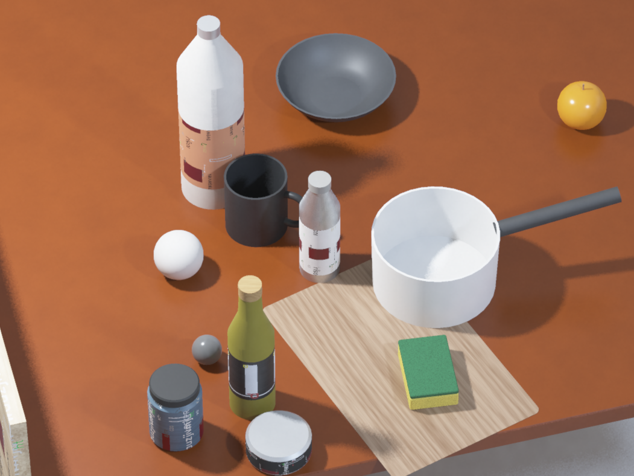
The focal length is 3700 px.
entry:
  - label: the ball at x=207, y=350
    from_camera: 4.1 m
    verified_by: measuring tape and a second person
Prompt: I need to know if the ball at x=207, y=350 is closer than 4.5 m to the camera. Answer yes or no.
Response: yes

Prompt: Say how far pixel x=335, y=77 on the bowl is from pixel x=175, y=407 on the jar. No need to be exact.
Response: approximately 0.6 m

